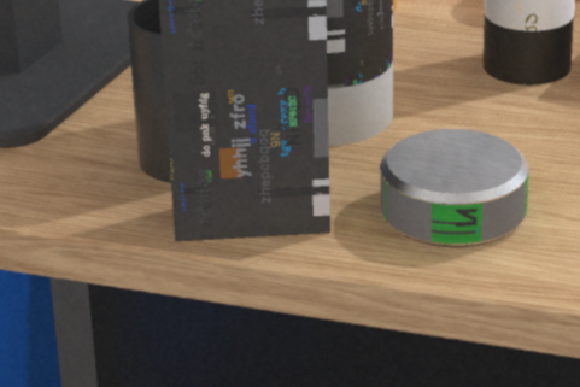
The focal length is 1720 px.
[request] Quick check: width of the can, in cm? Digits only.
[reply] 8.3
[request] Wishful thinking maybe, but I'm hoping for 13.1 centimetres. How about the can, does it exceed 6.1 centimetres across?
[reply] Yes.
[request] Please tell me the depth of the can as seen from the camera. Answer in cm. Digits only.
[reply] 95.6
